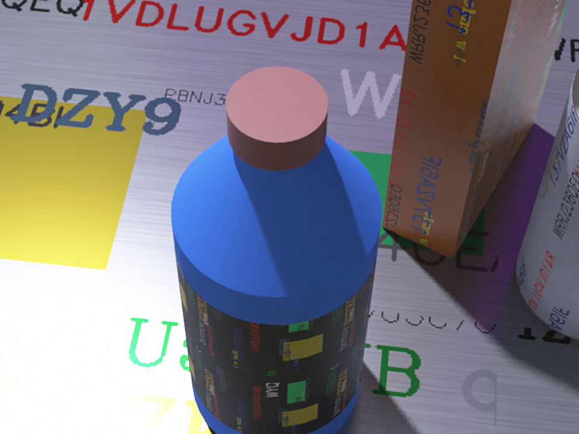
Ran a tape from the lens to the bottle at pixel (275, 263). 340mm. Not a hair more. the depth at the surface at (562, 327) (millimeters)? Depth: 463mm.
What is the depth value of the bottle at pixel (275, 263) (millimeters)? 340mm from the camera.
